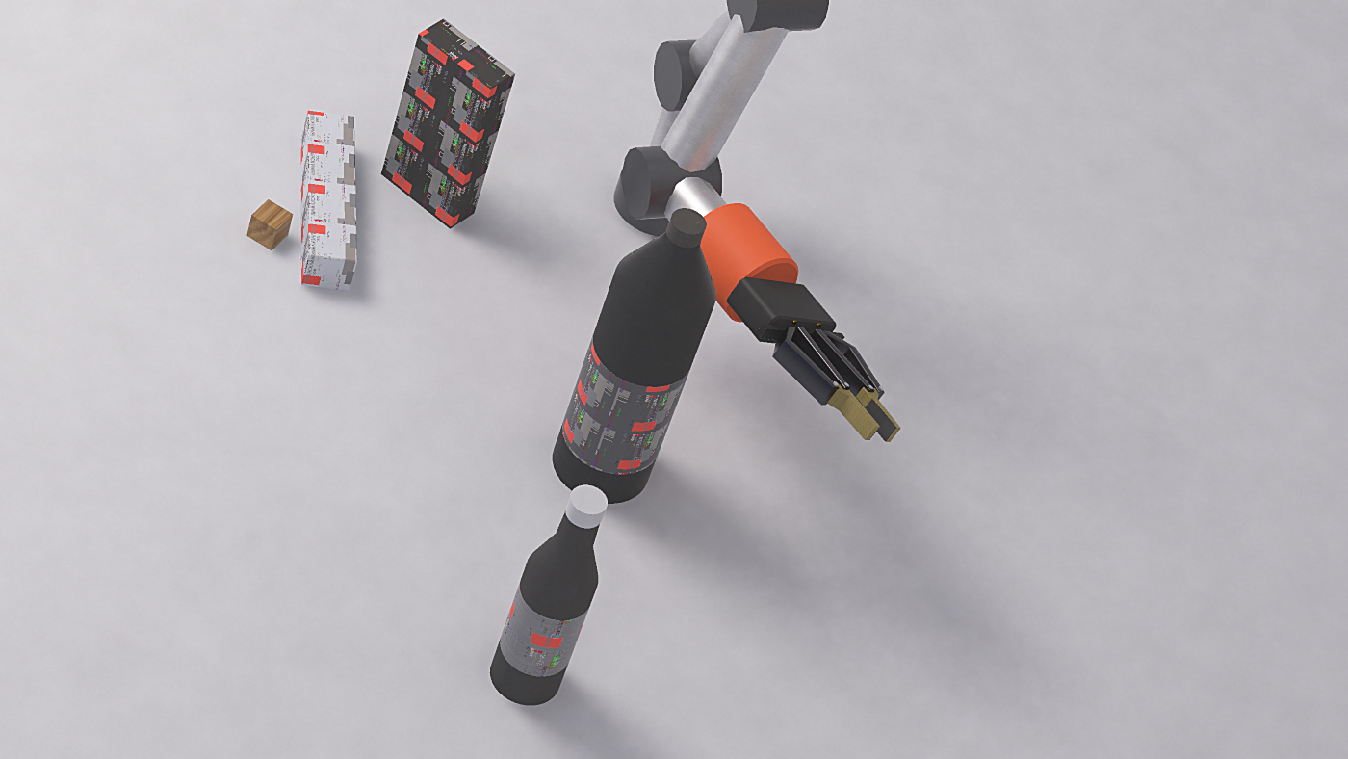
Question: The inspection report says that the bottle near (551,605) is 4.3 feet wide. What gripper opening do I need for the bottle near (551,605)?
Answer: About 0.2 feet, going by the photo. Is 4.3 feet a typo?

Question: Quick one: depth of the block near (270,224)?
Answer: 10.2 feet

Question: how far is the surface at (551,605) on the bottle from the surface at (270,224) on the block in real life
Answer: 1.8 feet

